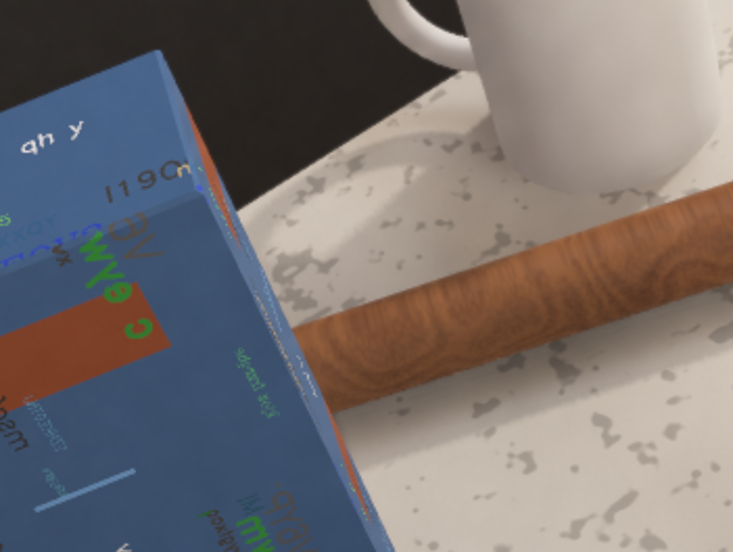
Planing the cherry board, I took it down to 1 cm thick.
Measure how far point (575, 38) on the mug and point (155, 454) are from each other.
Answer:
20 cm
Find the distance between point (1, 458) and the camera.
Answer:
28 cm
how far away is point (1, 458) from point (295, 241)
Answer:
24 cm
